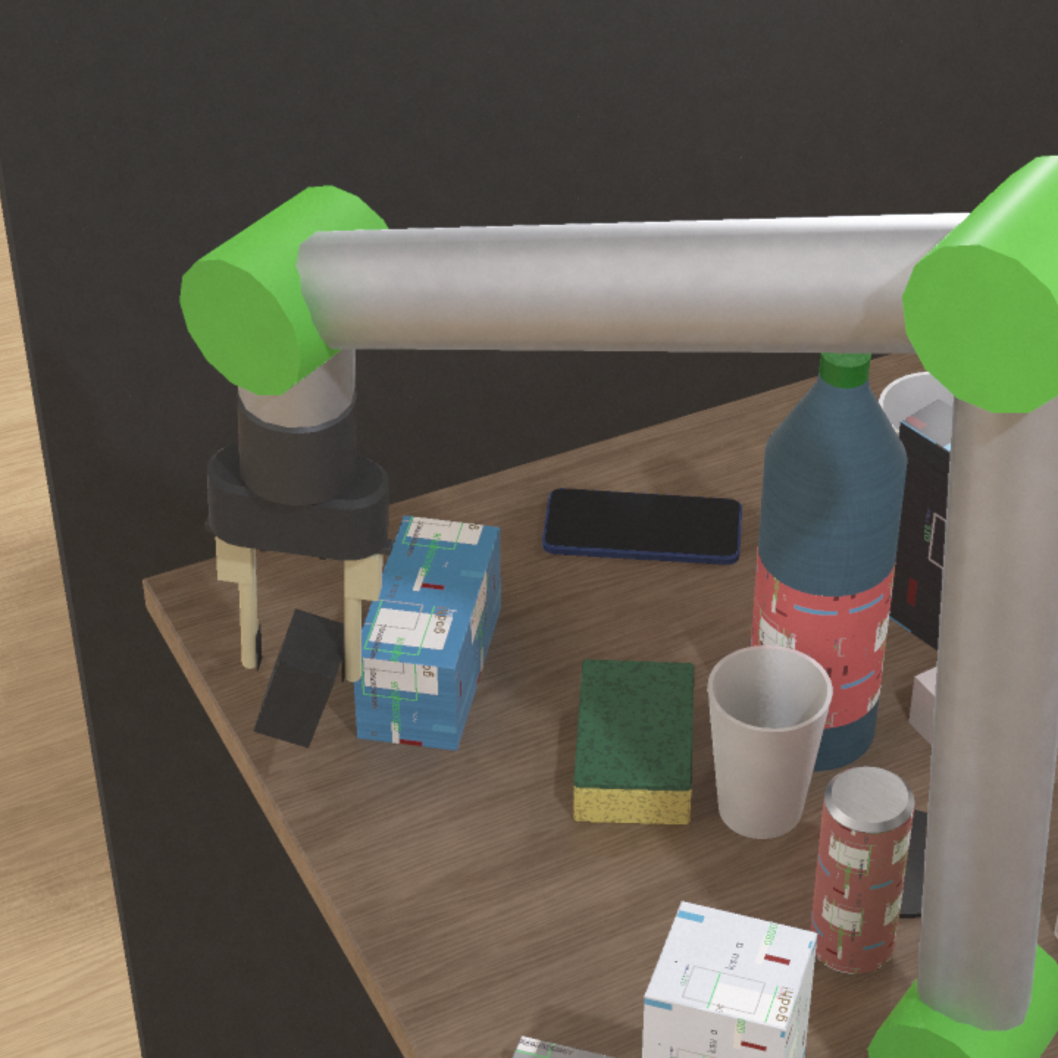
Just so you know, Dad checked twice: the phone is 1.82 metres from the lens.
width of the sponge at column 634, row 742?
About 0.07 metres.
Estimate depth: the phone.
1.82 metres.
